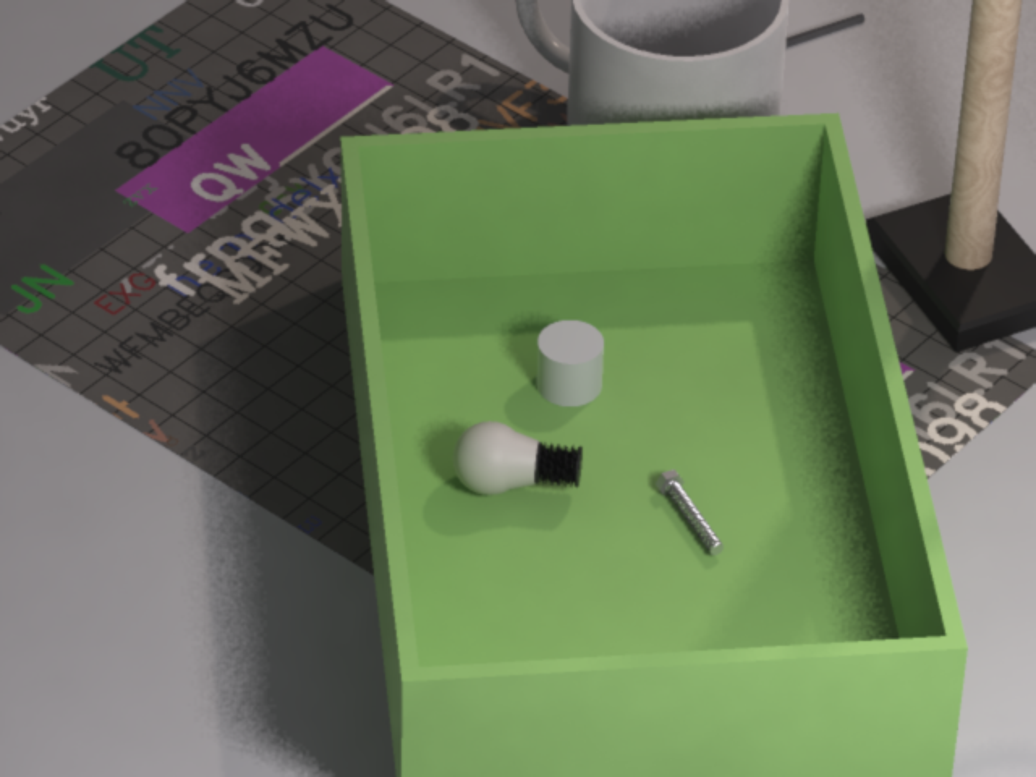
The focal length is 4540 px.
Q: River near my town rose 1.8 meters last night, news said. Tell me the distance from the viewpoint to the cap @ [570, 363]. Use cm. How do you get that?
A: Physical size ≈ 2.5 cm
Edge pixels: (538, 363), (602, 363)
Size in pixels = 602 − 538 = 64 px
Distance = focal length × physical size ÷ size in pixels = 4540 × 2.5 ÷ 64 = 177.3 cm
